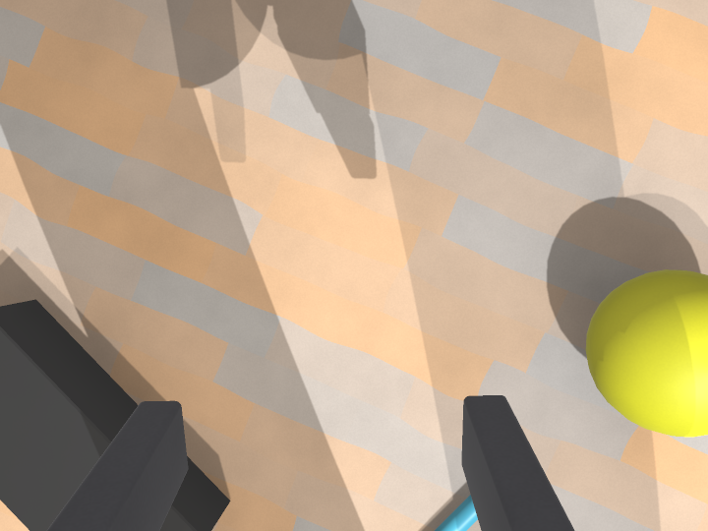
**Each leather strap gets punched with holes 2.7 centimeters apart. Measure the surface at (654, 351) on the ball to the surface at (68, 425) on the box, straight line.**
That's roughly 23.9 centimeters.

